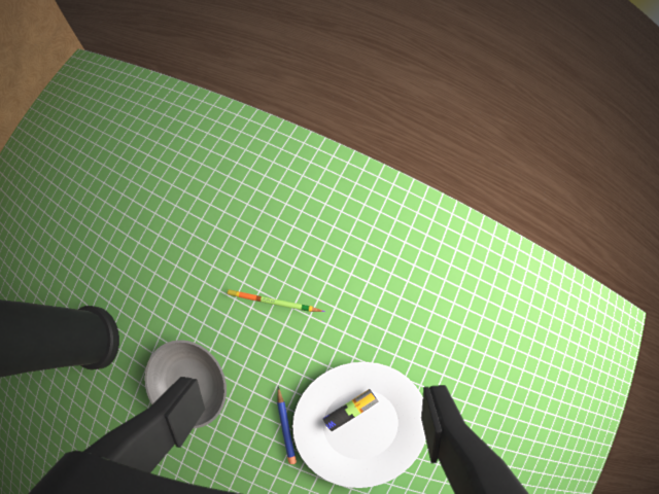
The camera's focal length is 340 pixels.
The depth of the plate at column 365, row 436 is 38.9 centimeters.
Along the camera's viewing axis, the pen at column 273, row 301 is 42.5 centimeters out.
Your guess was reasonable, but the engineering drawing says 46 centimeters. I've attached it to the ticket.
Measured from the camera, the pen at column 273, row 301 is 46 centimeters away.
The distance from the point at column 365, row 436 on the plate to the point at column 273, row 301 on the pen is 22.9 centimeters.
